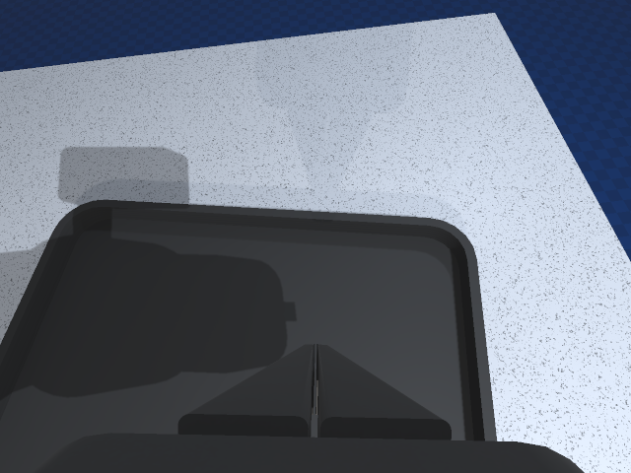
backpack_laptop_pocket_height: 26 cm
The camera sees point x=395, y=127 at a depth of 32 cm.
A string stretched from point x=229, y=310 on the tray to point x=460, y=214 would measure 19 cm.
